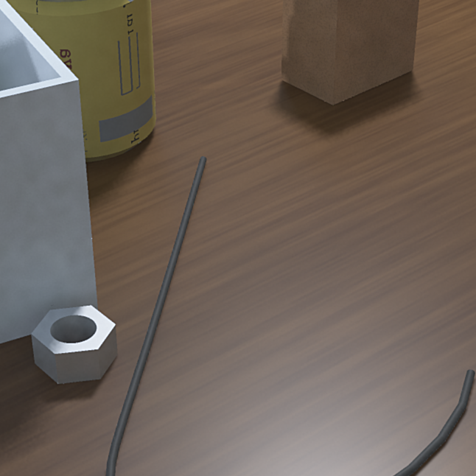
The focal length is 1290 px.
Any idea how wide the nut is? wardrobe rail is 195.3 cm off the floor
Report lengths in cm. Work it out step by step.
Depth ≈ 56.2 cm
Endpoints: (33, 349), (116, 340)
Size in the image = √((116 − 33)² + (349 − 340)²) = 83 px
Real size = depth × size in the image / focal length = 56.2 × 83 / 1290 = 3.6 cm
